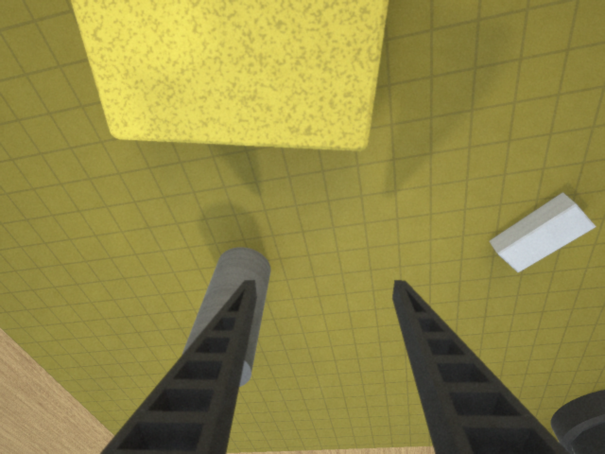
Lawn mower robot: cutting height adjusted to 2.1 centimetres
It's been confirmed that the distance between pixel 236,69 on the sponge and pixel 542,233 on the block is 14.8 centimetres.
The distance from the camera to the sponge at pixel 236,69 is 11.2 centimetres.
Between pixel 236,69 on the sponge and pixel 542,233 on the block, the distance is 14.8 centimetres.
